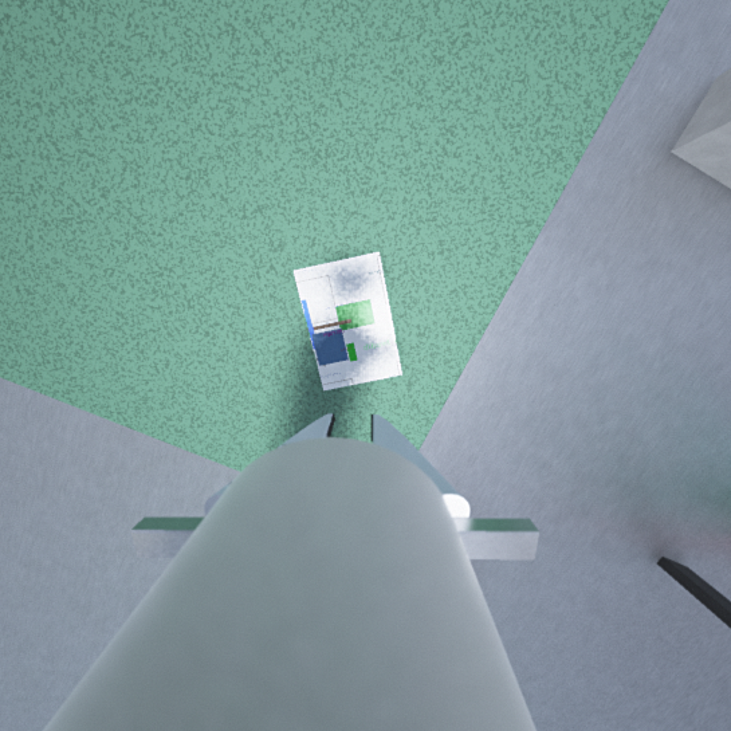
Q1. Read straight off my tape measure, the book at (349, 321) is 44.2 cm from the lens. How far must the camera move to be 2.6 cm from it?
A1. That would be 41.6 cm.

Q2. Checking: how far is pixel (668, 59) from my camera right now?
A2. It's 90.9 cm away.

